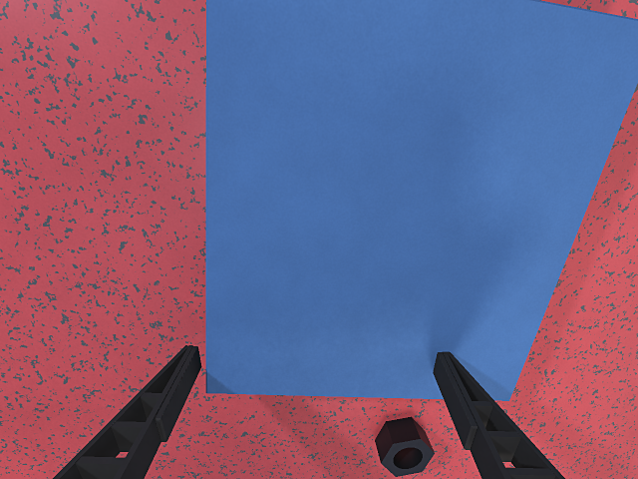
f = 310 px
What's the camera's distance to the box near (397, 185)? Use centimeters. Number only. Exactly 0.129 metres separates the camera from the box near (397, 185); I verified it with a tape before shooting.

12.9

